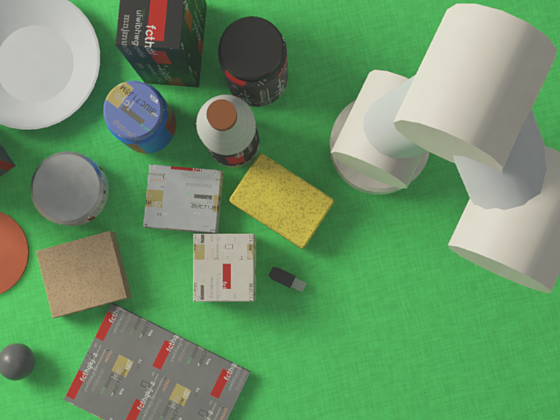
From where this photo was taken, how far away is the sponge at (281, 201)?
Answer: Approx. 985 mm
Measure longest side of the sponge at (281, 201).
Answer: Approx. 101 mm
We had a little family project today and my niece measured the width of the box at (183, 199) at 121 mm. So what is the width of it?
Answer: 121 mm
